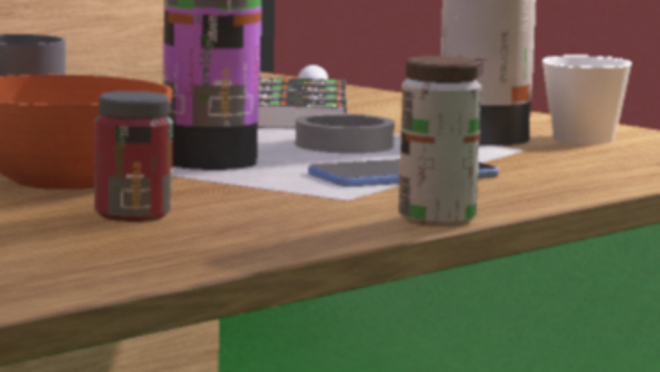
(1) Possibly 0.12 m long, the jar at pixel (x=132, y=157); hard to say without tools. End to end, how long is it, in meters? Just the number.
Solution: 0.1
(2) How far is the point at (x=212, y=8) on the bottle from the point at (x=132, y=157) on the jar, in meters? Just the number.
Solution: 0.27
